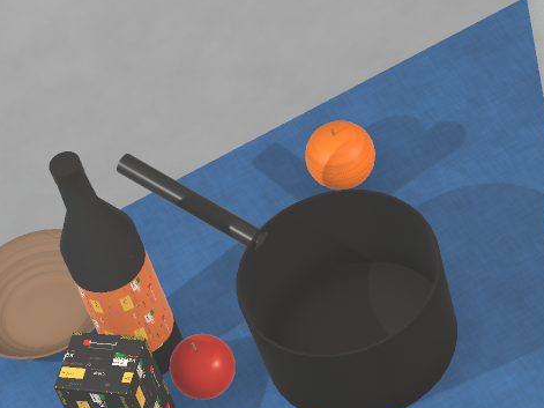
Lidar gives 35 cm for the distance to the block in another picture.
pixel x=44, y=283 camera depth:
271 cm.
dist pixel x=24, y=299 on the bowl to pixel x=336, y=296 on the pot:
33 cm.
